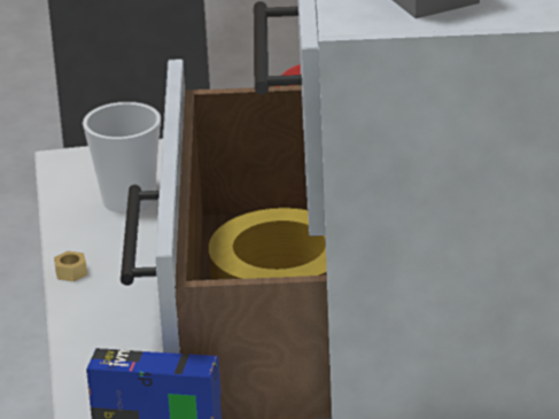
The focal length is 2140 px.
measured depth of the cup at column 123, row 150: 1.9 m.
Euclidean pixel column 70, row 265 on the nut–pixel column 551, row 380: 0.4 m.
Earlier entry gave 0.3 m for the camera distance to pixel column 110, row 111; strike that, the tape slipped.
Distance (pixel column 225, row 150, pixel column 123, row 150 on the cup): 0.1 m.
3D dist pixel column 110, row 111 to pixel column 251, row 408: 0.4 m.
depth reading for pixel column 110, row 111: 1.9 m.
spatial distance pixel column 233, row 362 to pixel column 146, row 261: 0.3 m.
